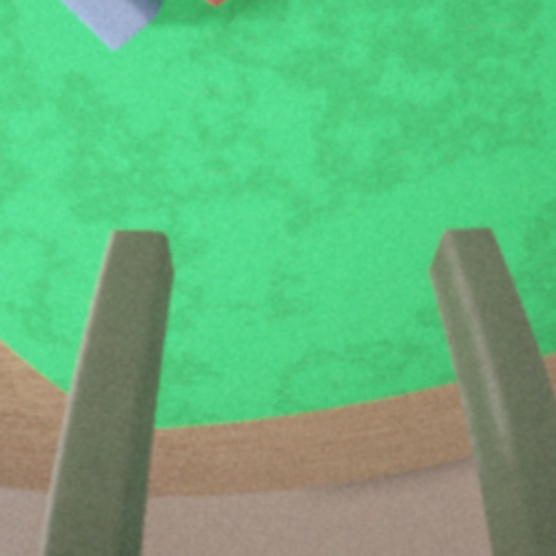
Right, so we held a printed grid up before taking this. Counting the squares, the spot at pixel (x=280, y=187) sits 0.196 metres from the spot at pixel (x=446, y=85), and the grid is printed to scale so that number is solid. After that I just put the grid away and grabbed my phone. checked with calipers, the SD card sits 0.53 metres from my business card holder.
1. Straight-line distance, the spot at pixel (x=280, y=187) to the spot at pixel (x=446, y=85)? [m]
I get 0.196 metres.
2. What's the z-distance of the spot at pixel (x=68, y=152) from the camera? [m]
That's 0.456 metres.
